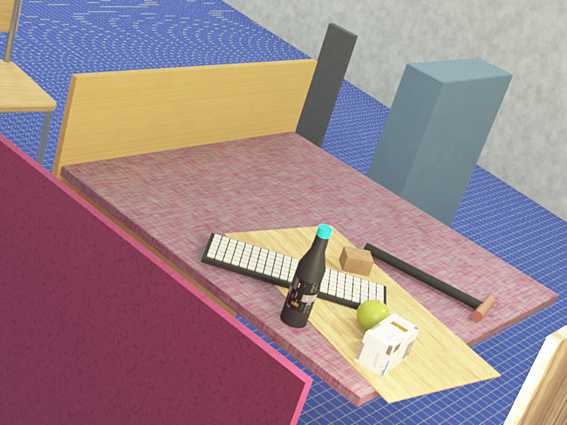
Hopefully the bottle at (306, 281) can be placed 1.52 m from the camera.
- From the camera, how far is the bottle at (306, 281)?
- 1.98 m
